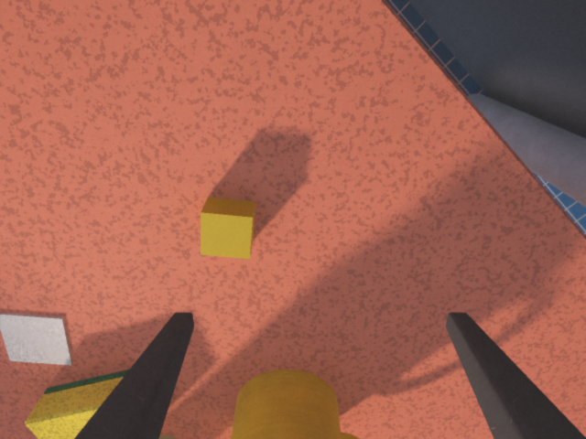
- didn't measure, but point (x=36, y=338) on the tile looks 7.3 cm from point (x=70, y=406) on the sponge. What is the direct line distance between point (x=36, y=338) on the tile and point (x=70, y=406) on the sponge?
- ~5.9 cm
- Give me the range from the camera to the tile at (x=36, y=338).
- ~31.1 cm
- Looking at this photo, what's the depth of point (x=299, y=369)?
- ~33 cm
